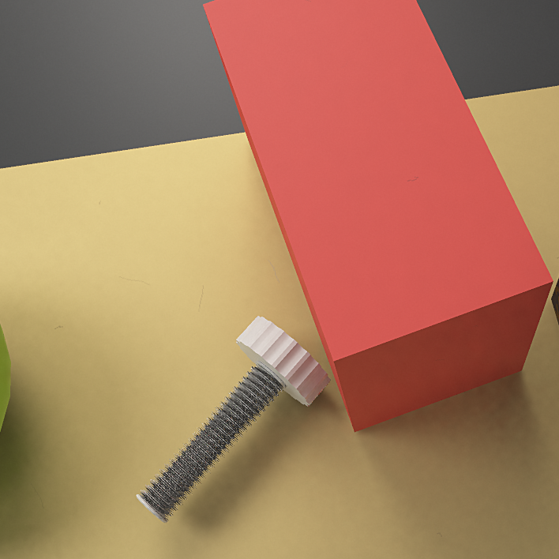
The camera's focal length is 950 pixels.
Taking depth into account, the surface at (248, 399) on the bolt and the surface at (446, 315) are 7.8cm apart.
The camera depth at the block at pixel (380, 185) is 23cm.
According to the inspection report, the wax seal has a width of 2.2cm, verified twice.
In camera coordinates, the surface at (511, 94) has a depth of 31.9cm.
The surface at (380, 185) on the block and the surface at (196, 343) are 9.8cm apart.
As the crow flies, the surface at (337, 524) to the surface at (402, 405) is 3.9cm.
